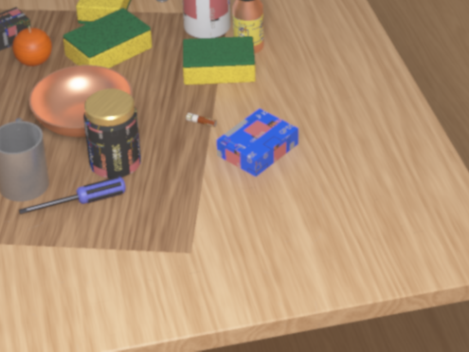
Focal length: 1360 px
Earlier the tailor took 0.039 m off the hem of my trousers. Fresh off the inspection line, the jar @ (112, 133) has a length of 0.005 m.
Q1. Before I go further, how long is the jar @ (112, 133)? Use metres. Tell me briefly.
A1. 0.005 m can't be right. It looks like about 0.12 m.

